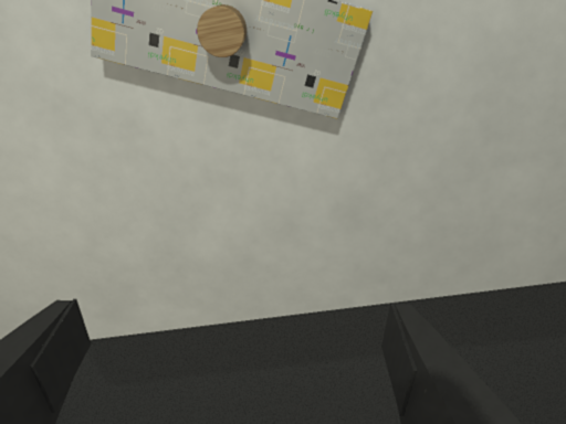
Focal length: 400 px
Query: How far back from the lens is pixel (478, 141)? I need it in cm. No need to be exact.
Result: 43cm
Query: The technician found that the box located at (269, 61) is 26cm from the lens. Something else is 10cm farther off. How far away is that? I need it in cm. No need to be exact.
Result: 36cm
